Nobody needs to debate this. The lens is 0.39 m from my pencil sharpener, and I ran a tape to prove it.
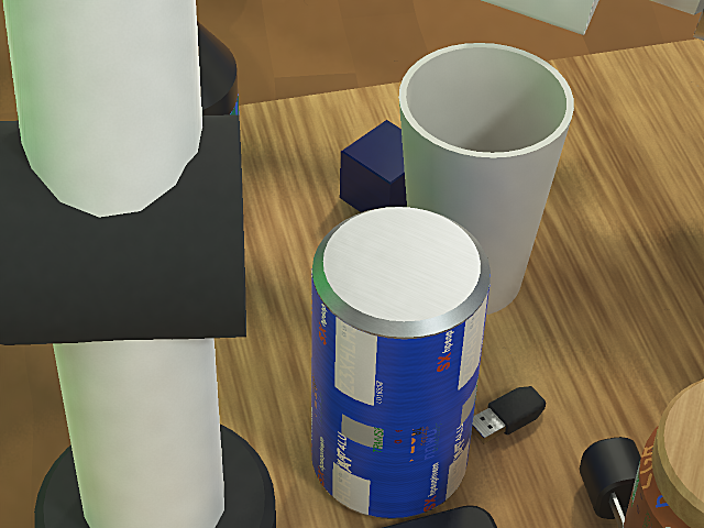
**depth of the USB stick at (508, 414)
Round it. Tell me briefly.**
Looks like 0.67 m.

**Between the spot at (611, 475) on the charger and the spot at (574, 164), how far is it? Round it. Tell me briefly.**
0.21 m or so.

